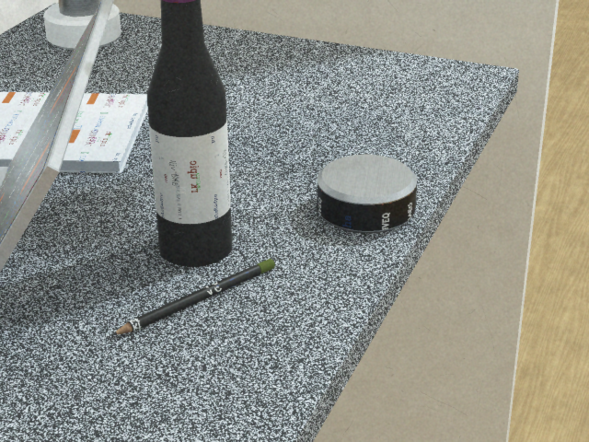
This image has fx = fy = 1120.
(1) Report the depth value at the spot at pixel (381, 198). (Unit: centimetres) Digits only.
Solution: 92
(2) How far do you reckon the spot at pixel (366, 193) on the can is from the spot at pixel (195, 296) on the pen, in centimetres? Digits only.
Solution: 17.5
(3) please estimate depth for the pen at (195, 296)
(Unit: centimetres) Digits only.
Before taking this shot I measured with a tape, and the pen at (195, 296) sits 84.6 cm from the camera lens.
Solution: 84.6
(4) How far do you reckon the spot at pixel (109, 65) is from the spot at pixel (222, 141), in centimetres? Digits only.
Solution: 44.1
